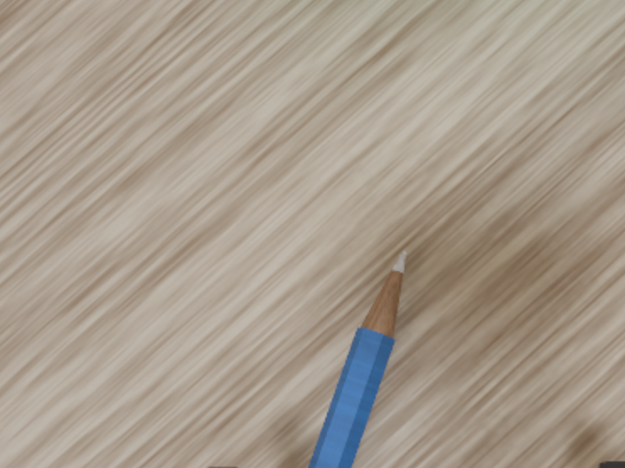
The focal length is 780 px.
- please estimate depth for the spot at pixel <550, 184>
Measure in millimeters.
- Around 203 millimetres.
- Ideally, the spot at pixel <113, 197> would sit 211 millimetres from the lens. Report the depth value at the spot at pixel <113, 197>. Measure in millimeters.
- Around 230 millimetres.
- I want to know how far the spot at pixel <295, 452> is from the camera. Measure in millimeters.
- Around 200 millimetres.
